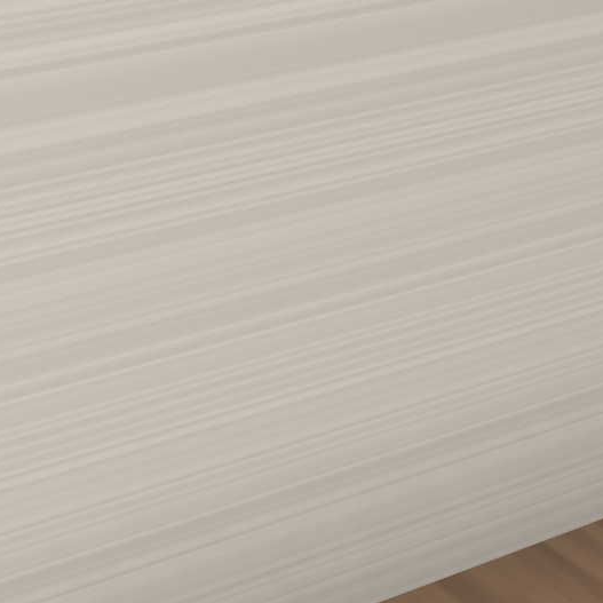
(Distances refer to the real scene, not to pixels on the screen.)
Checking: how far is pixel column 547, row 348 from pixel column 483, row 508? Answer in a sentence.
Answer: A straight line from pixel column 547, row 348 to pixel column 483, row 508 would be 2.6 centimeters long.
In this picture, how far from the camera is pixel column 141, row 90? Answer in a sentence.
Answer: The distance between the lens and pixel column 141, row 90 is 27.8 centimeters.
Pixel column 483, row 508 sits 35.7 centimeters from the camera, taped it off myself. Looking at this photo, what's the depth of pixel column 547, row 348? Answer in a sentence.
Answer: The distance between the lens and pixel column 547, row 348 is 35.4 centimeters.
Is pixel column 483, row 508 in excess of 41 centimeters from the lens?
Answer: nope
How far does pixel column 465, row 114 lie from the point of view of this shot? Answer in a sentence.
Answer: The range from the camera to pixel column 465, row 114 is 32.7 centimeters.
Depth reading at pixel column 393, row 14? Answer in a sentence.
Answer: Pixel column 393, row 14 has a depth from the camera of 31.2 centimeters.
